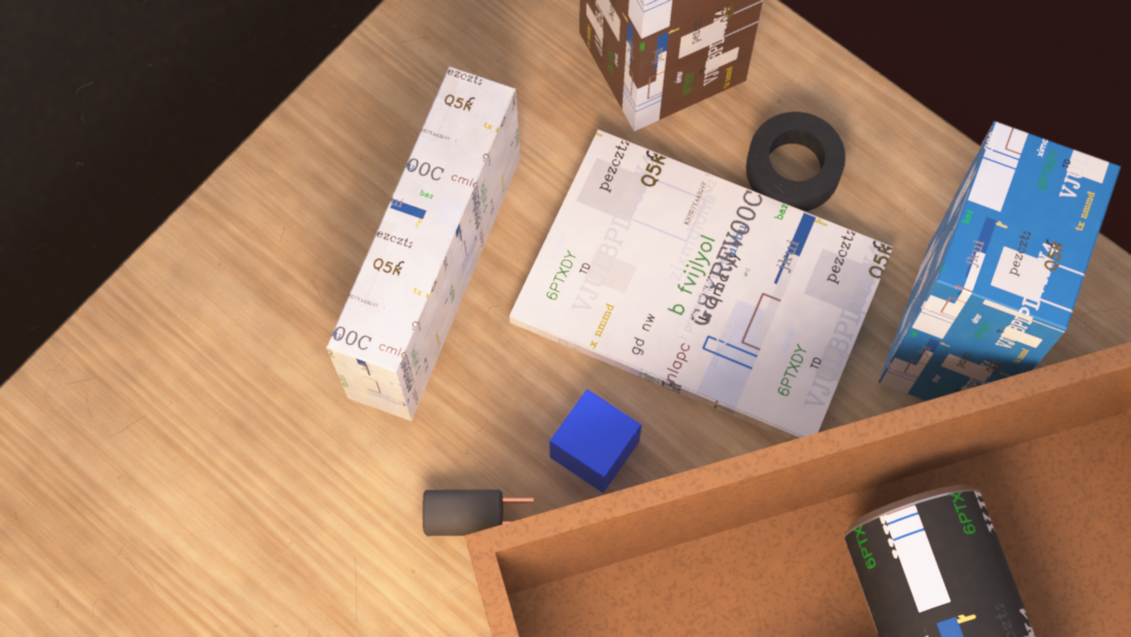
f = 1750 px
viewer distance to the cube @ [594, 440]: 927 millimeters
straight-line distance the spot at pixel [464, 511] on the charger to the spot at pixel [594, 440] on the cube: 79 millimeters
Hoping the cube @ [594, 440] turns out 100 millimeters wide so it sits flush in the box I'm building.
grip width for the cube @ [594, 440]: 39 millimeters
